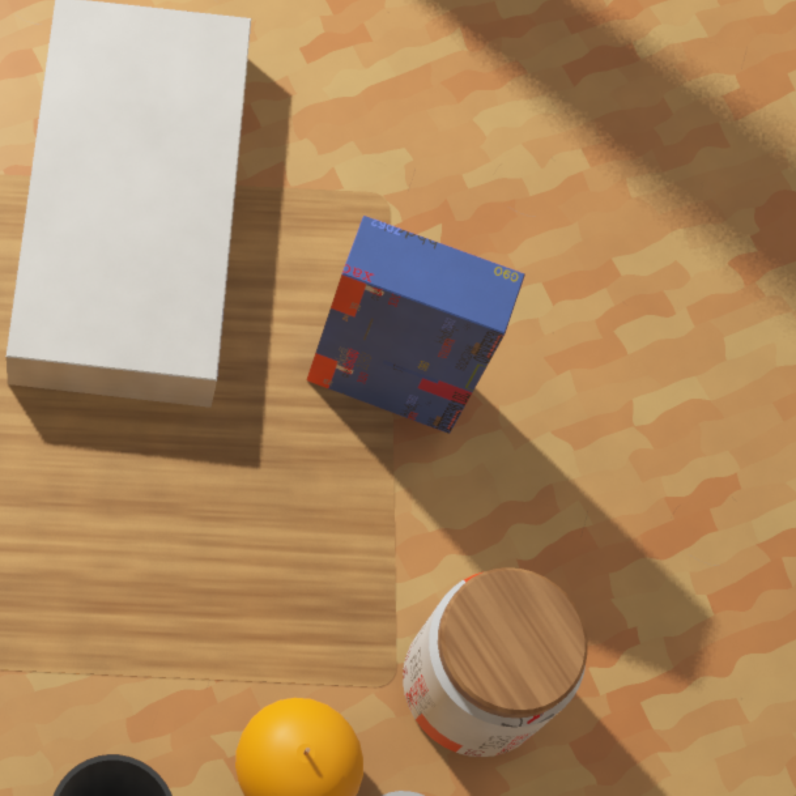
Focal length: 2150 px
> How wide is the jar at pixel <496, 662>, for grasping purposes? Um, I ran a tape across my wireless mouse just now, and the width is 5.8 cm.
8.5 cm
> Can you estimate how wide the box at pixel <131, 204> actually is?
12.6 cm
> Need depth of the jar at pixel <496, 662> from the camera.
115 cm
